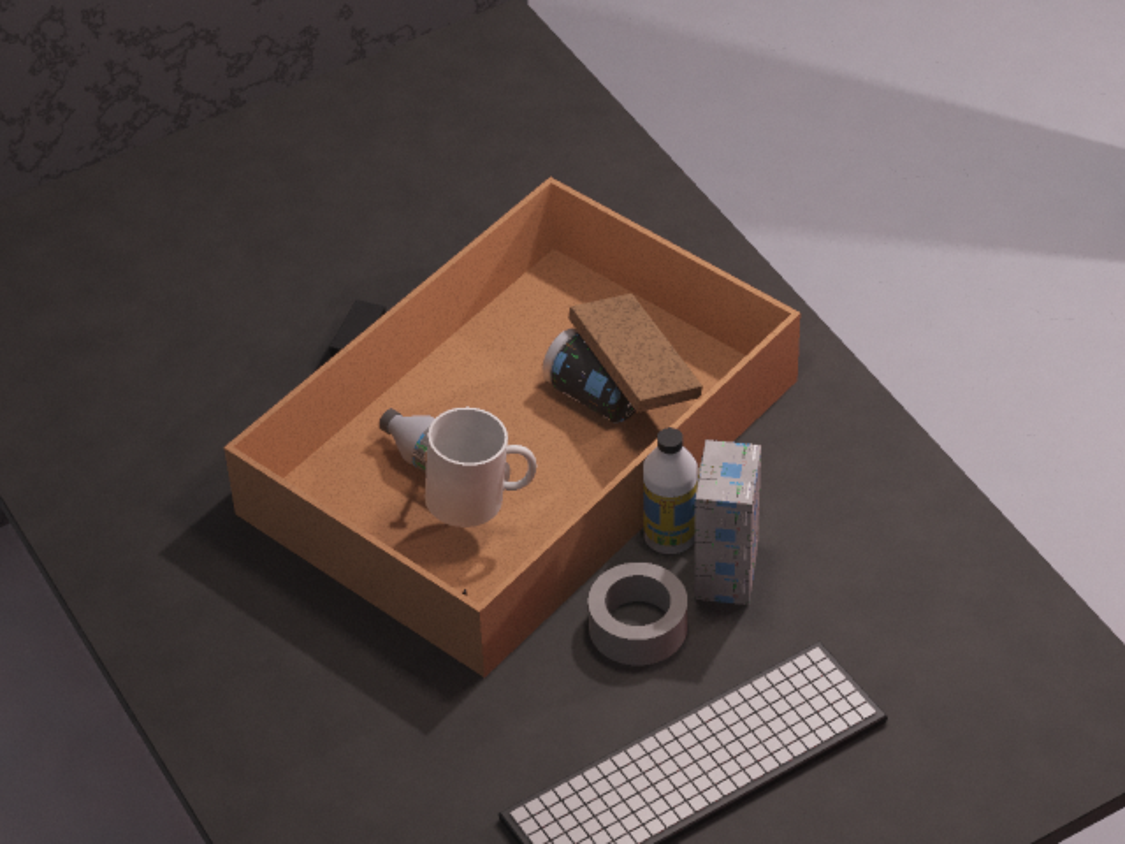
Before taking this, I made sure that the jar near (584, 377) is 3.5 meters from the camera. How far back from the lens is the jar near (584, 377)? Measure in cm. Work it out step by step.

Distance ≈ 350.0 cm (your figure)
Answer: 350.0 cm
